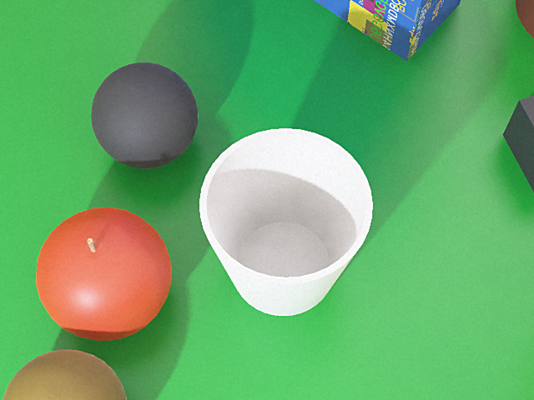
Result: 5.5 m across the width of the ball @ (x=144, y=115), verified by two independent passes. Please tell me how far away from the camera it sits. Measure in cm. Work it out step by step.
5.5 m can't be right, so I'll go by the picture.
Physical size: about 5.5 cm
Opposite edges: (91, 115), (197, 115)
Size in pixels = 197 - 91 = 106 px
Focal length: about 880 px
Distance = focal length * physical size / size in pixels = 880 * 5.5 / 106 = 45.7 cm
